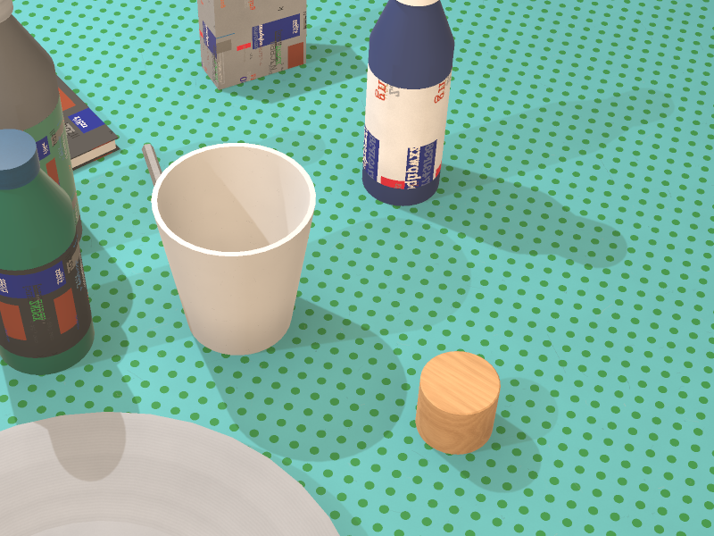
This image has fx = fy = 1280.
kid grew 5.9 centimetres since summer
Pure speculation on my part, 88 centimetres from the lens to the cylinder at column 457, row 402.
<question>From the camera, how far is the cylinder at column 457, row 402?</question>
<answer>Around 65.6 centimetres</answer>
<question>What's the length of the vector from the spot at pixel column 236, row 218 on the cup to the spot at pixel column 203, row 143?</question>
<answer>Around 12.8 centimetres</answer>
